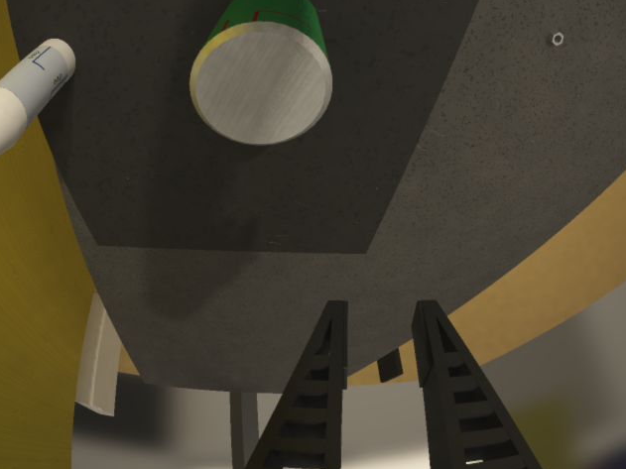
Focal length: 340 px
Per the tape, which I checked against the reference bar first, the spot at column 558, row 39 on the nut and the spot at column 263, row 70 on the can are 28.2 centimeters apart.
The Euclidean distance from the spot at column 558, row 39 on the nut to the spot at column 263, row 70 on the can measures 28.2 centimeters.
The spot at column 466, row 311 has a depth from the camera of 262.6 centimeters.
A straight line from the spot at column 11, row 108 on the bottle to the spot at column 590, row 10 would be 48.2 centimeters long.
